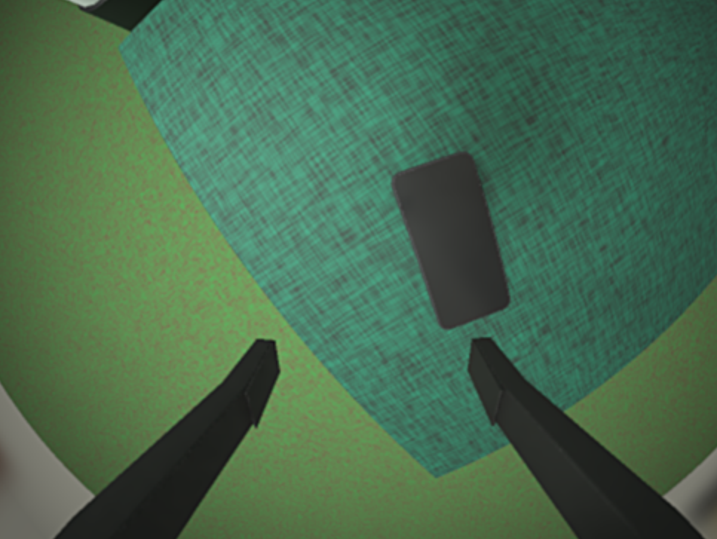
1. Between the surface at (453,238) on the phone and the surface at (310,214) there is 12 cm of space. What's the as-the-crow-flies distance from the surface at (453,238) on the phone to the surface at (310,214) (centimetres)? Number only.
12
